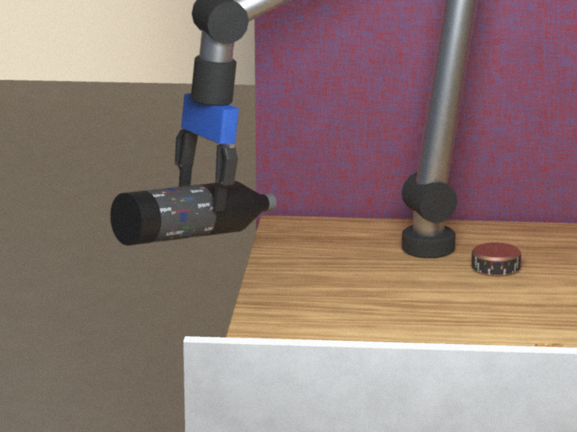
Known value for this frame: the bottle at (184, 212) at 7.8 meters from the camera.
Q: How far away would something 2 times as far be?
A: 15.6 meters
